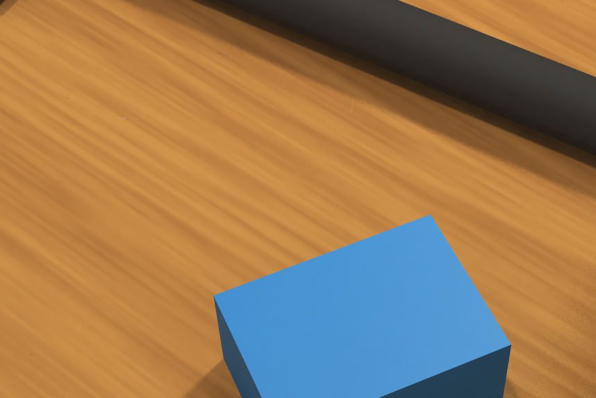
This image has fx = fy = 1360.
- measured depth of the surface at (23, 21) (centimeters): 52
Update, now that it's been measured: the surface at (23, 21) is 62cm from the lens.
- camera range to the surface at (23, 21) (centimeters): 62
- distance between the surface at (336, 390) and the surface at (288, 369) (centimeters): 2
